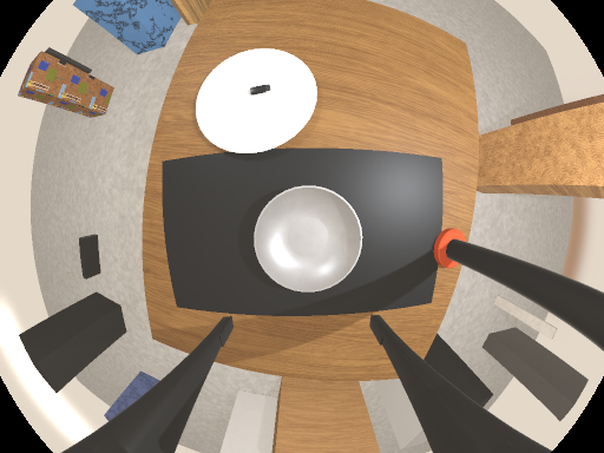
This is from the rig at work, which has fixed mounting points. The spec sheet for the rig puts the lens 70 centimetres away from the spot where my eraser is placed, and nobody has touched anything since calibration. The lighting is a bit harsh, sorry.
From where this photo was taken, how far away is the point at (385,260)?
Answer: 40.1 centimetres
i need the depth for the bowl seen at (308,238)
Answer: 39 centimetres
